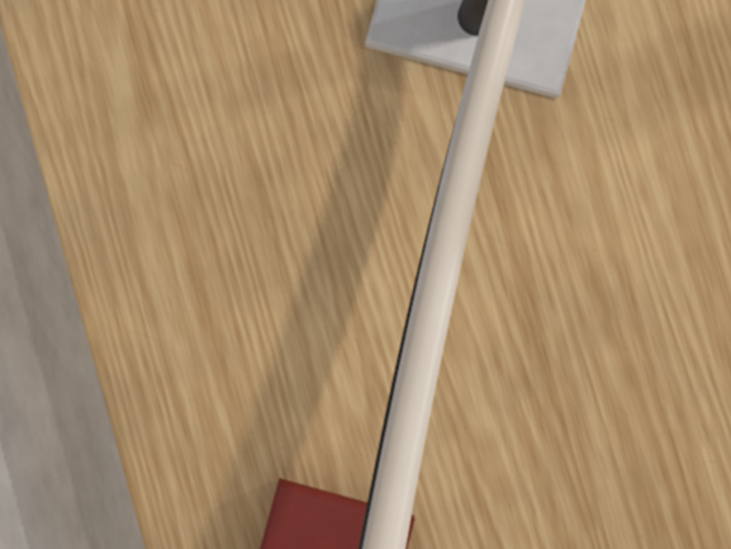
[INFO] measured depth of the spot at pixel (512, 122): 618 mm
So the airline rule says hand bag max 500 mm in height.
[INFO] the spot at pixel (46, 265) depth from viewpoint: 834 mm
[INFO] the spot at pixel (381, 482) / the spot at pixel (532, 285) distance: 305 mm
